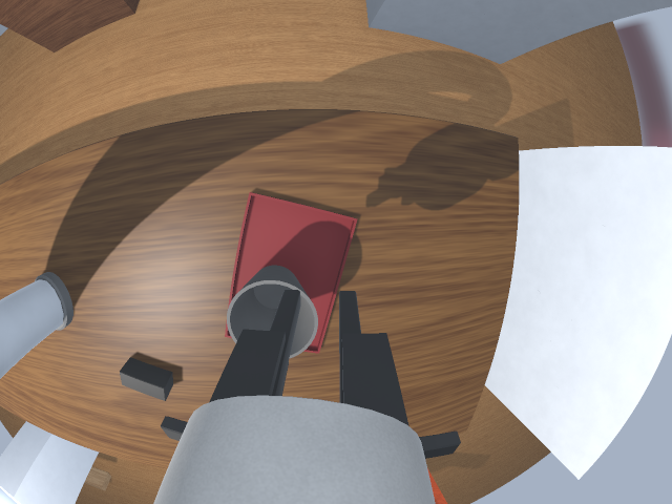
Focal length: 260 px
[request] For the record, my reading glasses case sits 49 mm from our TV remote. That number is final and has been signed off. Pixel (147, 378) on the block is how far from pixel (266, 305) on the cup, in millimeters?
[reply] That's roughly 205 mm.
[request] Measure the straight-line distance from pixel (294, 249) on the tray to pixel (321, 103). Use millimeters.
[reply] It's about 846 mm.
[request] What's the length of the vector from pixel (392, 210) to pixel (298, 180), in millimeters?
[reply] Around 114 mm.
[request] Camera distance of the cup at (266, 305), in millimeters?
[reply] 290 mm, roughly.
